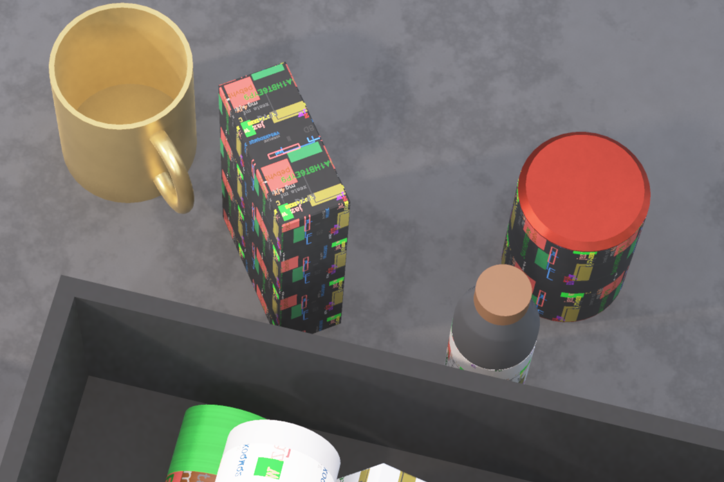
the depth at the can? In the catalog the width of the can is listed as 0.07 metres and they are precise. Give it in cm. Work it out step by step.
Actual size = 7.0 cm (given)
Endpoints: (511, 208), (636, 245)
Apparent size = √((636 − 511)² + (245 − 208)²) = 130 px
Focal length ≈ 2420 px
Depth = focal length × actual size ÷ apparent size = 2420 × 7.0 ÷ 130 = 130.3 cm
